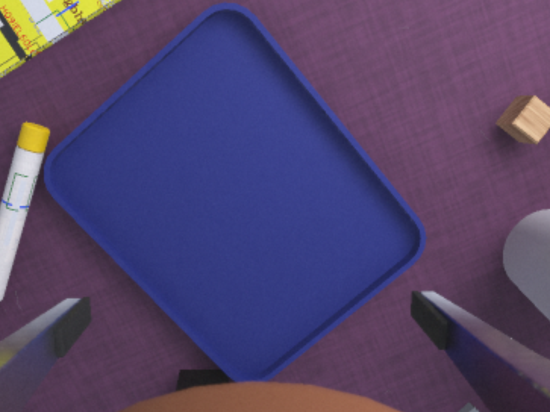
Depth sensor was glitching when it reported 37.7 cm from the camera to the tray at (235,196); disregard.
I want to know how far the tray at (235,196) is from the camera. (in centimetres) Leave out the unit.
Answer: 31
